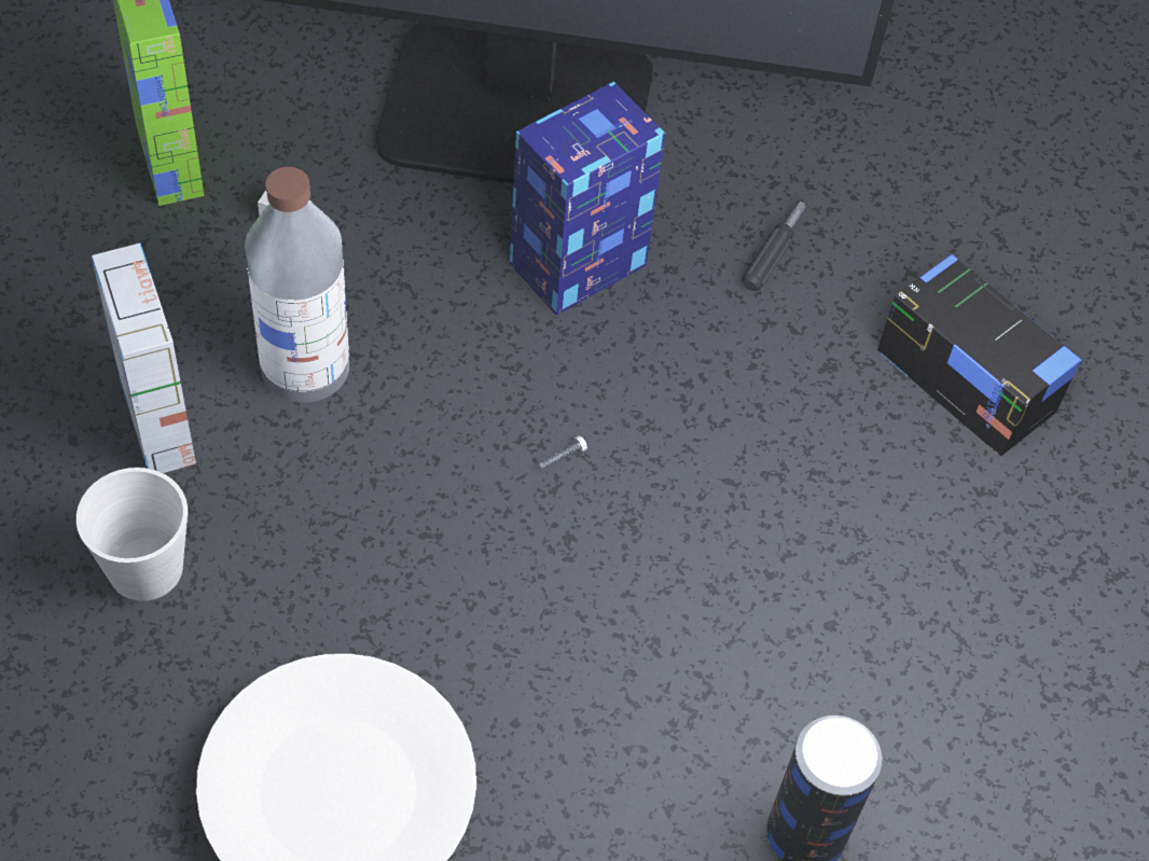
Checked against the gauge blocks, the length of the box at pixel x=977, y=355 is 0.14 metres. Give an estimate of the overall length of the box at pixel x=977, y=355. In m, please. 0.14 metres.
